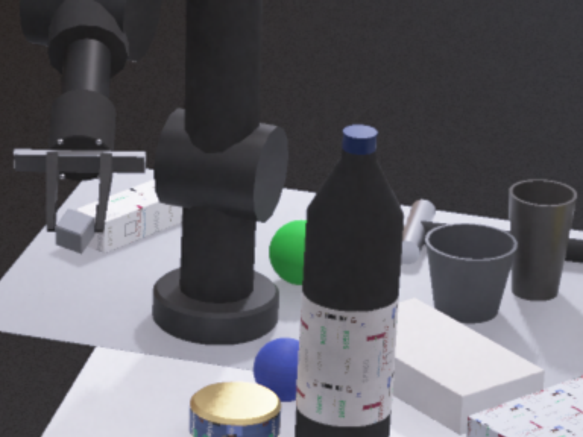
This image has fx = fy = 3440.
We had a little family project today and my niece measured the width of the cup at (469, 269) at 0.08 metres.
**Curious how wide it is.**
0.08 metres wide.

